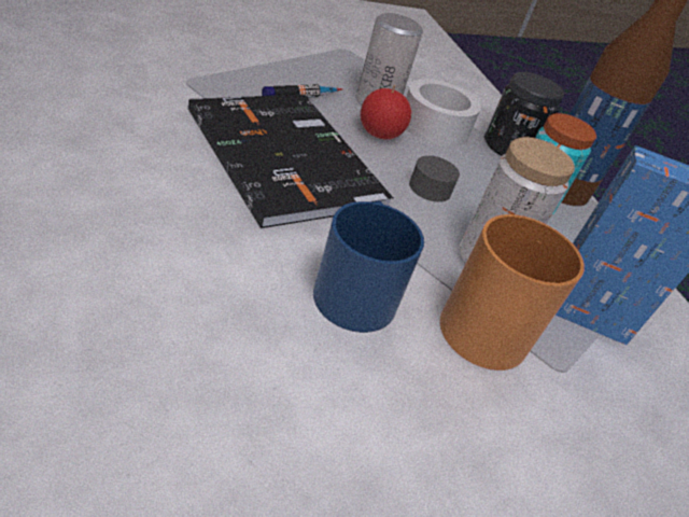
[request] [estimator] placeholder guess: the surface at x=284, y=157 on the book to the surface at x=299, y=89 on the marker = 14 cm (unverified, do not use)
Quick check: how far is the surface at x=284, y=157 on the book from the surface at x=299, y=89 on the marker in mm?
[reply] 176 mm.
